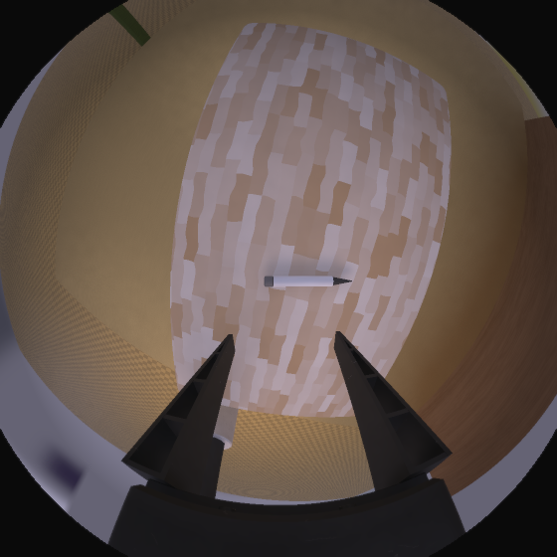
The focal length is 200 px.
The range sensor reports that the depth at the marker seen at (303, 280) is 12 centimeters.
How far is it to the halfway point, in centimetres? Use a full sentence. Going by the figure you gave, it's 6 centimeters.
